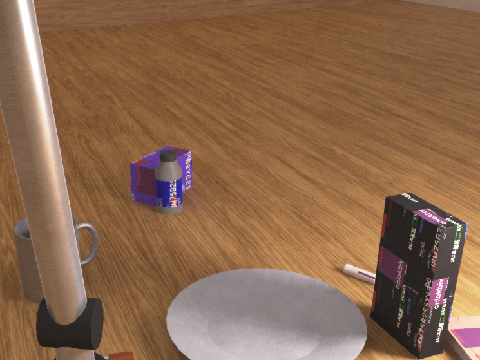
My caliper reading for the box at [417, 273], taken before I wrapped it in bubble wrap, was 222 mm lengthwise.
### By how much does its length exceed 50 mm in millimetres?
172 mm

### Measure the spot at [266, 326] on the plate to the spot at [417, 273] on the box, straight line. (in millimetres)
244 mm

